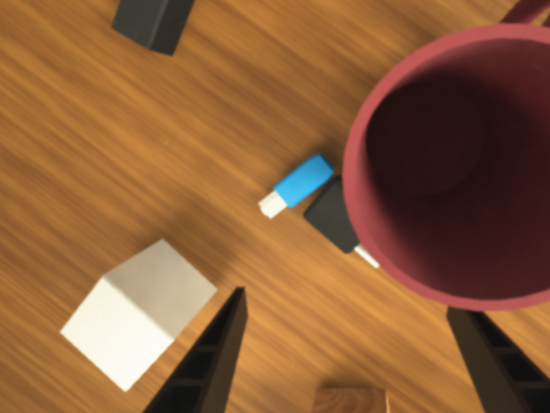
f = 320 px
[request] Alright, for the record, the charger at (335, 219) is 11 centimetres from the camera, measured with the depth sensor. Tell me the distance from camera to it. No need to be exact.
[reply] 11 centimetres
